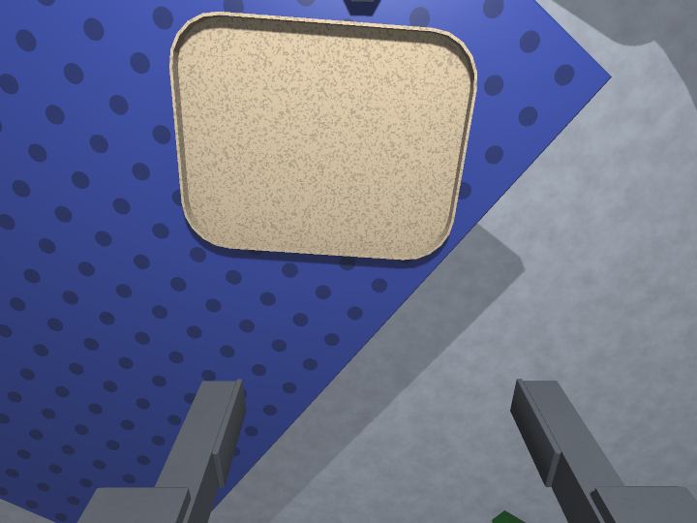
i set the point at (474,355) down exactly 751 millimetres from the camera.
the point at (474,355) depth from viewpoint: 751 millimetres.
